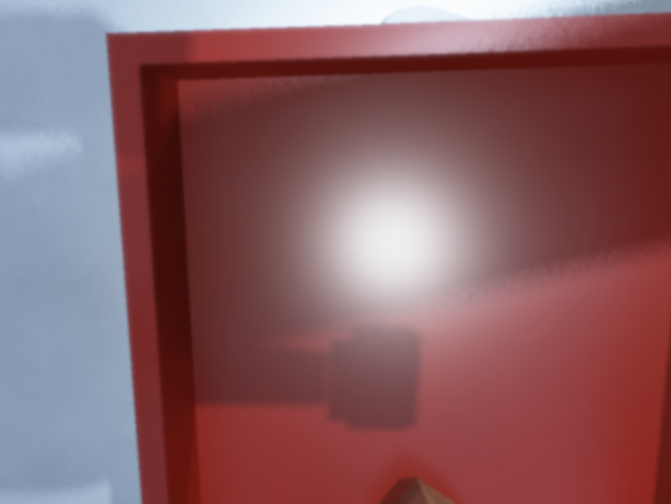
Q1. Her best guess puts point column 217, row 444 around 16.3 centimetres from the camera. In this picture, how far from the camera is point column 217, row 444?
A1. 21.7 centimetres

